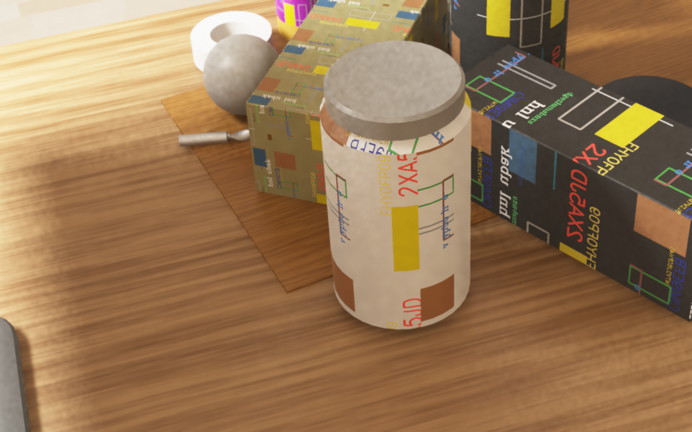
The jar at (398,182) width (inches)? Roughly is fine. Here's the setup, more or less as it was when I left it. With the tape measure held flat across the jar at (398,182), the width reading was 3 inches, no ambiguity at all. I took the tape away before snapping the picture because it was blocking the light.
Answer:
3
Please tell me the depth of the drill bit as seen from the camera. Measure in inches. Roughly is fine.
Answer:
35
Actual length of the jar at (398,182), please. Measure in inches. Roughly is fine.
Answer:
6
